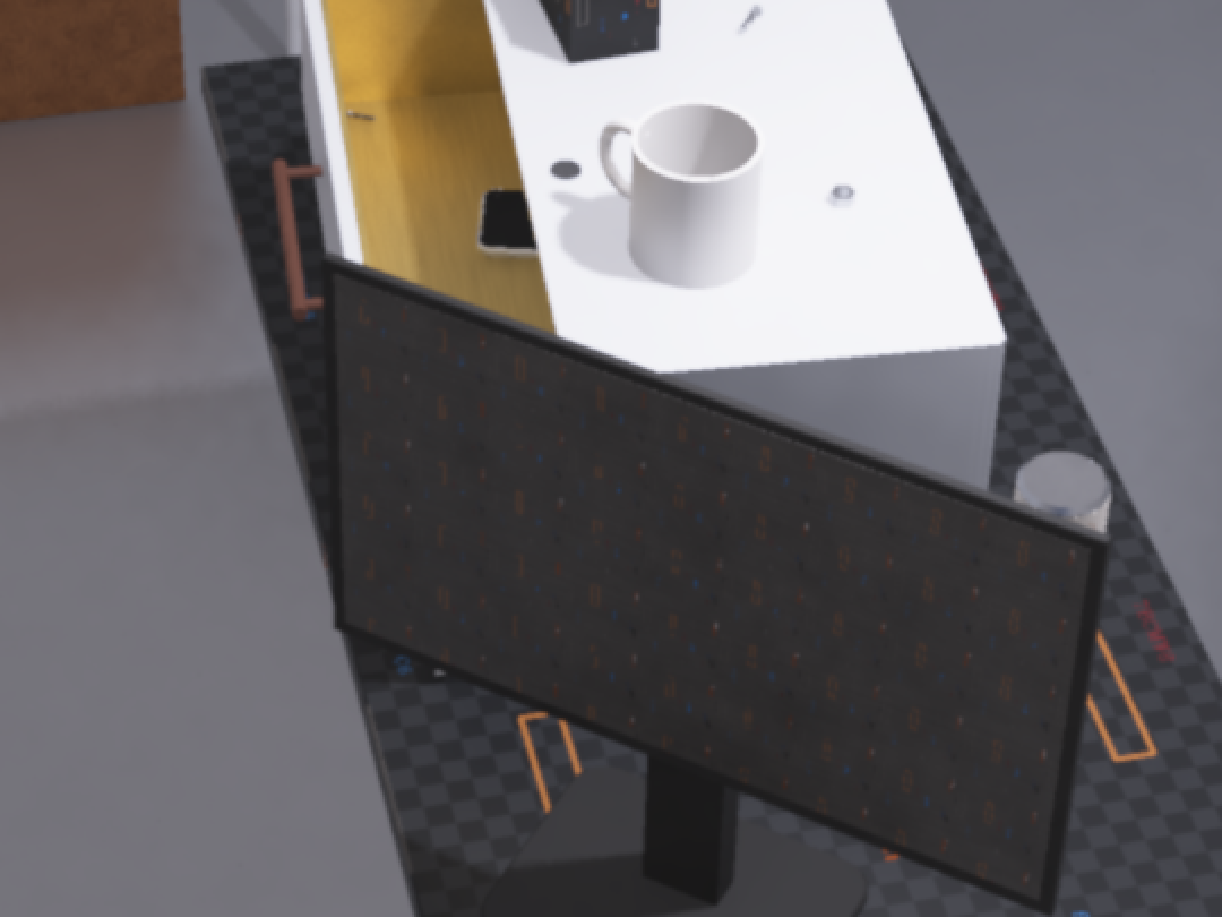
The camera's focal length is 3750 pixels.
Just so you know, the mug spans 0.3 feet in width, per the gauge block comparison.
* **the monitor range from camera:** 7.6 feet.
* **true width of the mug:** 0.3 feet.
